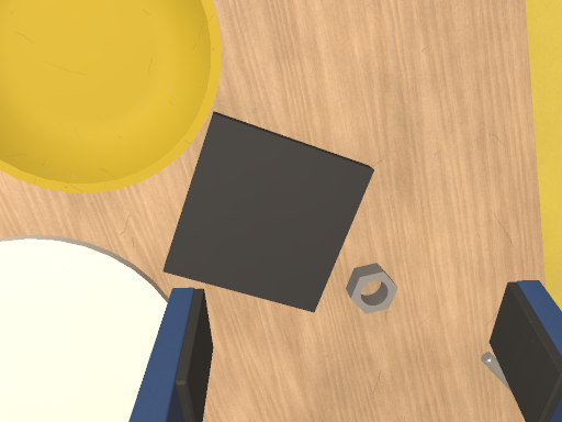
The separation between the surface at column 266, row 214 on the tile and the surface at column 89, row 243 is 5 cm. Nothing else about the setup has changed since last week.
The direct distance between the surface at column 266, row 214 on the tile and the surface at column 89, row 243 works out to 5 cm.
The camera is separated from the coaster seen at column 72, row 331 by 14 cm.
